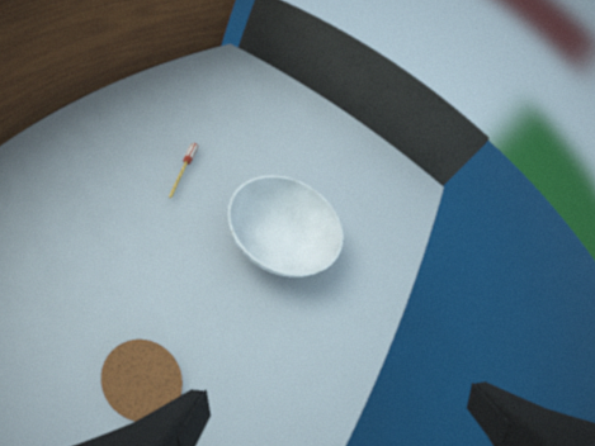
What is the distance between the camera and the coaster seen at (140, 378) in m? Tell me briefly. Around 0.281 m.
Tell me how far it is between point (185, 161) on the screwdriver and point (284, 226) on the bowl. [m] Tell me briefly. roughly 0.185 m
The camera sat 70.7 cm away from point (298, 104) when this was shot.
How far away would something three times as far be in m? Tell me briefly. It works out to 2.121 m.
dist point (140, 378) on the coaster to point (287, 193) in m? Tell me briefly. Straight line: 0.327 m.
